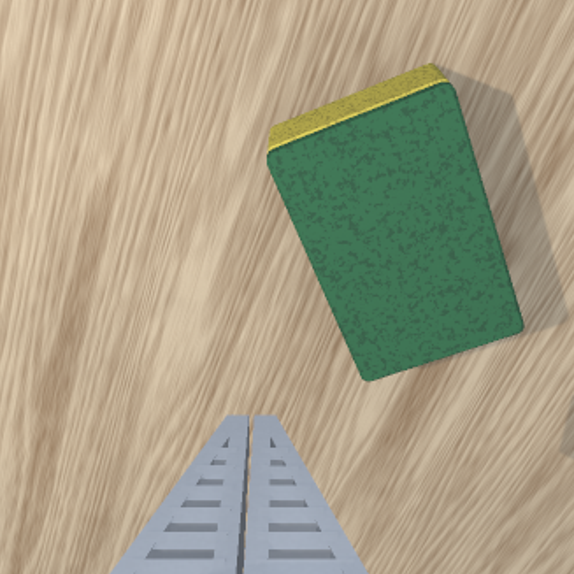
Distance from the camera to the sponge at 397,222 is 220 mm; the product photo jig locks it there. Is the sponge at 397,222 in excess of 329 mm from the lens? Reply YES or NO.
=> NO
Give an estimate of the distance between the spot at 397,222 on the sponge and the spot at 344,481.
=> around 142 mm
